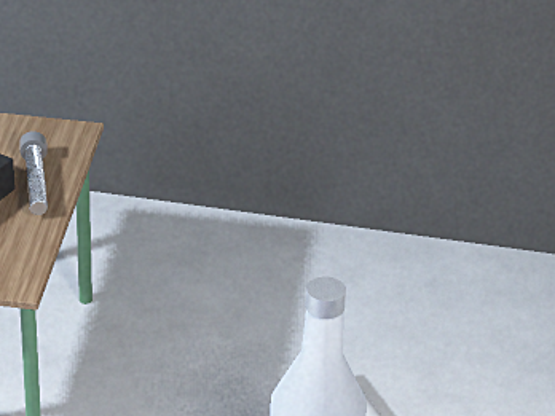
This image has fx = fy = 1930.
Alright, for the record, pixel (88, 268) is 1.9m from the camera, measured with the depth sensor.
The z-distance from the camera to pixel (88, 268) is 1.9m.
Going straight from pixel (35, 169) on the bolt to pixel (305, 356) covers 0.37m.
